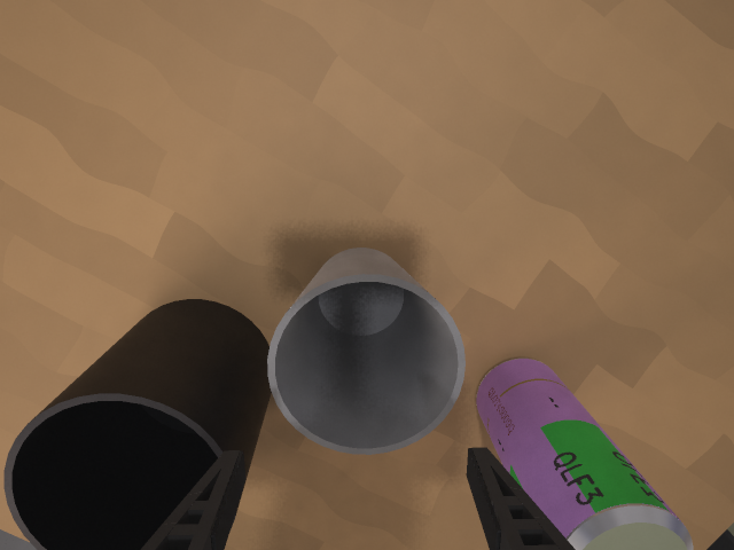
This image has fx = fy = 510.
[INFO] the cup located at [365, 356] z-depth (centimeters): 28
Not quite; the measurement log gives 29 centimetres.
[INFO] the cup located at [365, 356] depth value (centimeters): 29
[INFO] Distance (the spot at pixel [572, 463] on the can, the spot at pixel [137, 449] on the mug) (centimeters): 23
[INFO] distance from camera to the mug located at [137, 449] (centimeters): 29
